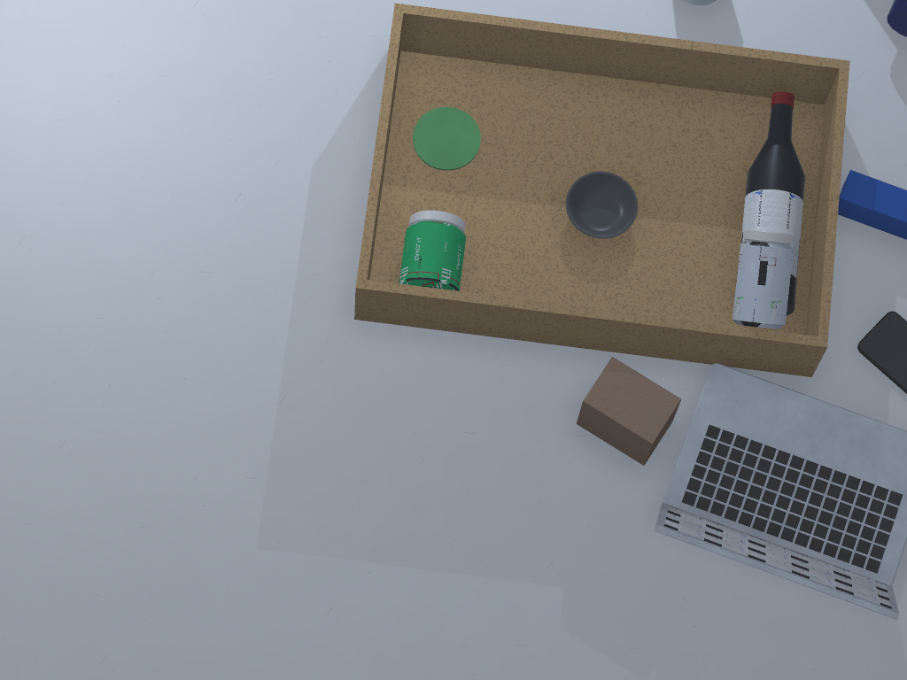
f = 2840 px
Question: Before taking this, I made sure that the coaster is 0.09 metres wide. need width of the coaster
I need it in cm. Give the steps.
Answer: True size = 9.0 cm, as given
So the width is 9.0 cm.
